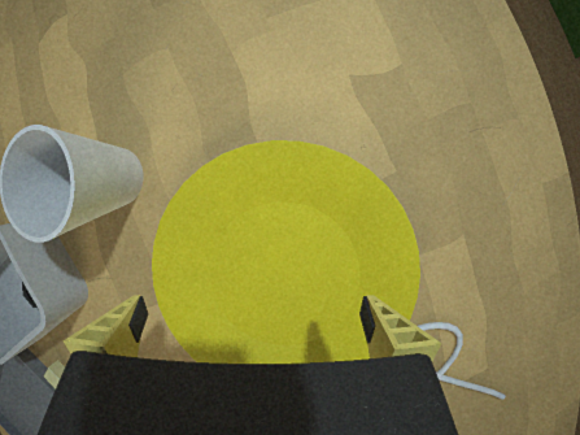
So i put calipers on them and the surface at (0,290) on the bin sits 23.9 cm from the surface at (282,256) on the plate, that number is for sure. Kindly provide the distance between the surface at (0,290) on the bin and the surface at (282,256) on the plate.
23.9 cm.
